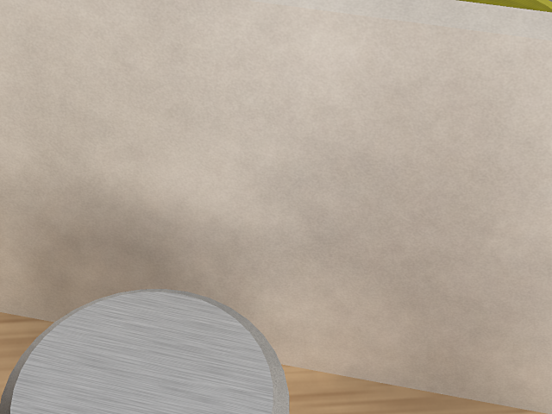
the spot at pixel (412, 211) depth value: 324 mm.
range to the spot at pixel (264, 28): 283 mm.
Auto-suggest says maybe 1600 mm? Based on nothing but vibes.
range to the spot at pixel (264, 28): 283 mm.
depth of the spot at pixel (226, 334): 281 mm.
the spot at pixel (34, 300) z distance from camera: 410 mm.
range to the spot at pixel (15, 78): 319 mm.
